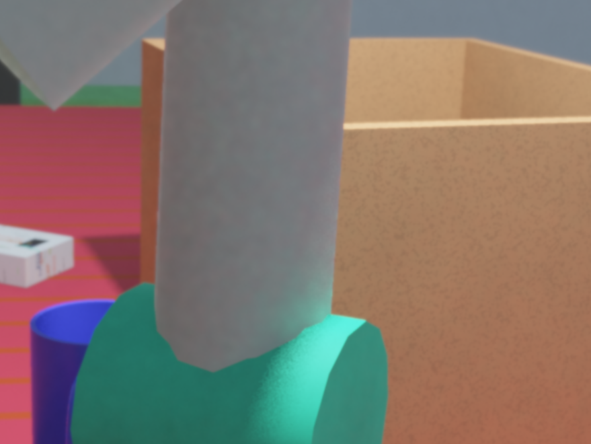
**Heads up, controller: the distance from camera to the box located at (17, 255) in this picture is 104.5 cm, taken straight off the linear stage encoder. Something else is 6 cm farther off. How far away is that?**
110.5 cm

